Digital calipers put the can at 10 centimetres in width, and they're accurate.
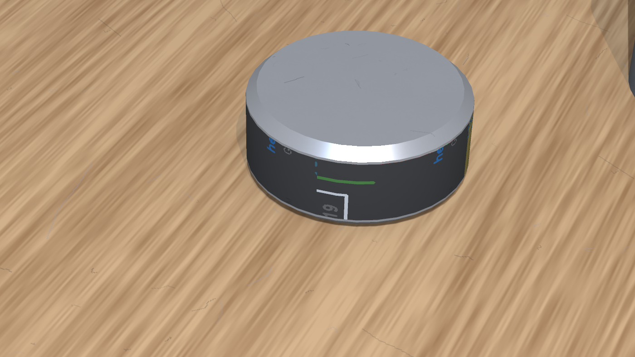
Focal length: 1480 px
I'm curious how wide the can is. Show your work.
True span = 10.0 cm, as given
So the width is 10.0 cm.
